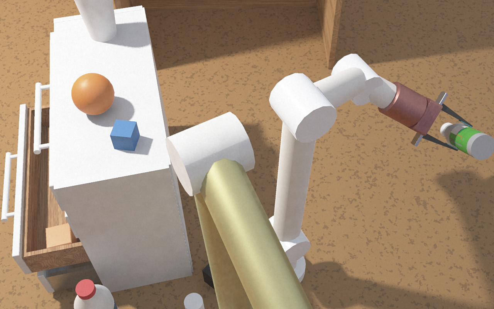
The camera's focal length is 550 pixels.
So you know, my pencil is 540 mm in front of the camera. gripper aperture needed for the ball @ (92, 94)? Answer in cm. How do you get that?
Depth ≈ 86.0 cm
Opposite edges: (77, 78), (108, 108)
Size in pixels = sqrt((108 - 77)^2 + (108 - 78)^2) = 43 px
True size = depth * size in pixels / focal length = 86.0 * 43 / 550 = 6.7 cm
